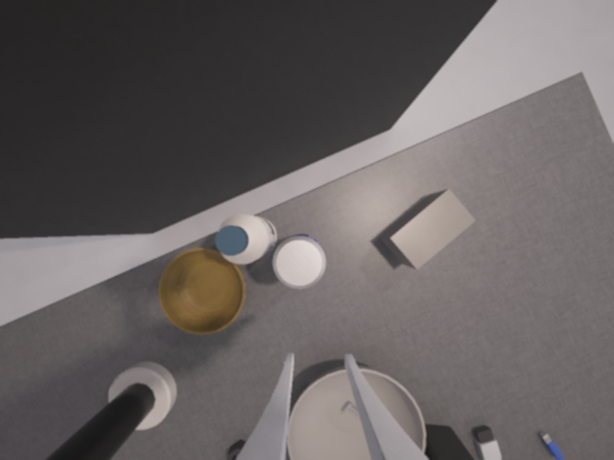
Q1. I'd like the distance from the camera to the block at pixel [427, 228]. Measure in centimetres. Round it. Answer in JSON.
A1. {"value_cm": 34}

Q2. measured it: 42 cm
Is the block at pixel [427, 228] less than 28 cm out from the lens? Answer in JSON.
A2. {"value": false}

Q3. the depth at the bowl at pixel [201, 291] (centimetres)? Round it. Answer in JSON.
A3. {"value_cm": 48}

